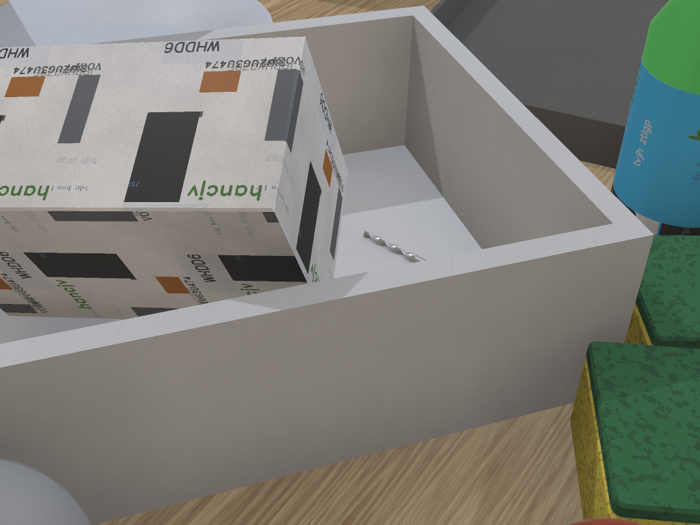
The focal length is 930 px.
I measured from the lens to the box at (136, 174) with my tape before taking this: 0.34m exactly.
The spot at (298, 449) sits 0.372m from the camera.
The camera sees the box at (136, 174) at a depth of 0.34m.
